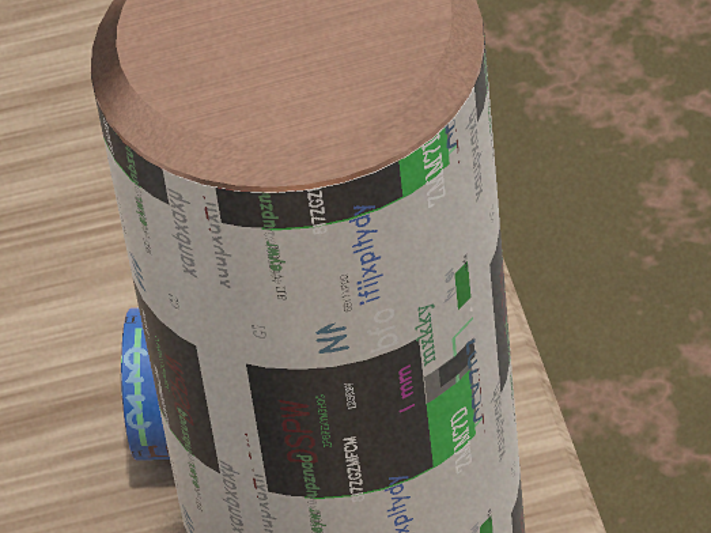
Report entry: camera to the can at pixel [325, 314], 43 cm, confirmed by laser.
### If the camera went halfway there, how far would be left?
That would be 21.5 cm.

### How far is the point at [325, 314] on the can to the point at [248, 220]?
Straight line: 2 cm.

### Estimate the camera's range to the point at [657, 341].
The camera is 167.7 cm from the point at [657, 341].

